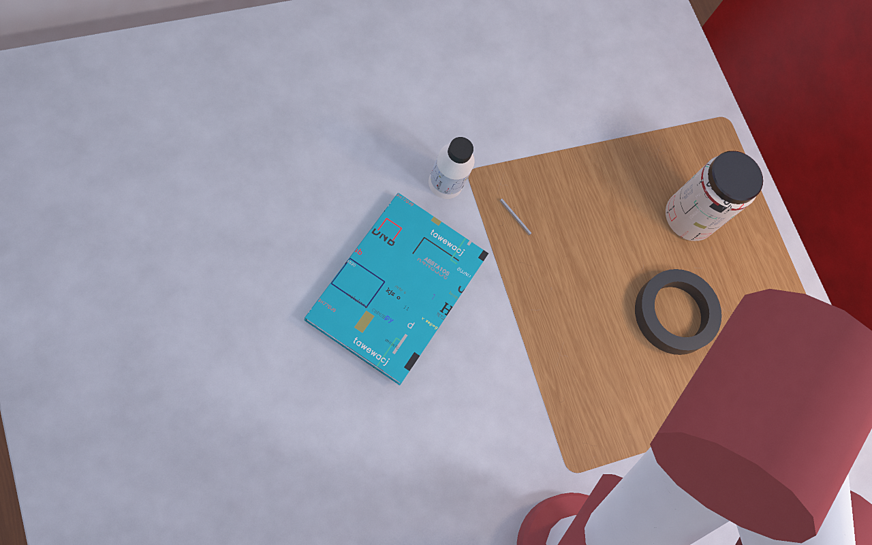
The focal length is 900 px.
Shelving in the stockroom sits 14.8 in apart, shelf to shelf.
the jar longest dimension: 5.7 in.
